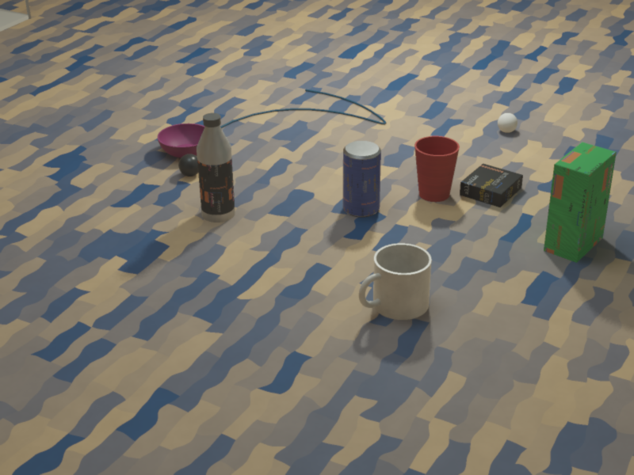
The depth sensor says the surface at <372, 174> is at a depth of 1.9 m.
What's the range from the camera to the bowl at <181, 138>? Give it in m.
2.21 m
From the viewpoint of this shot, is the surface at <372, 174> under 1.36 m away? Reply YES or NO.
NO
